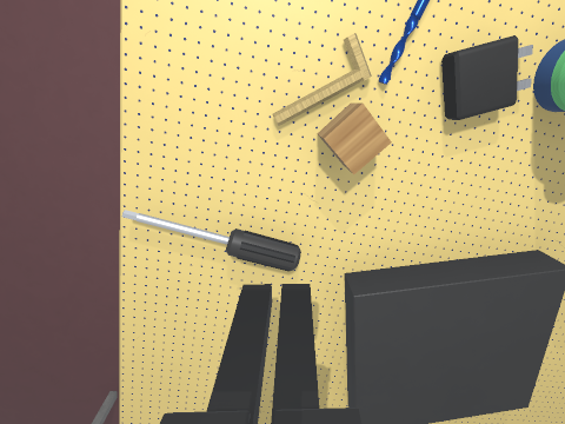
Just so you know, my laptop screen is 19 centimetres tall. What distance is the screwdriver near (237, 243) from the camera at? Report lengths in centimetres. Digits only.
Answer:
22.2
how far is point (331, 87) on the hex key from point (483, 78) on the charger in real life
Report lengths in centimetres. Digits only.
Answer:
10.5
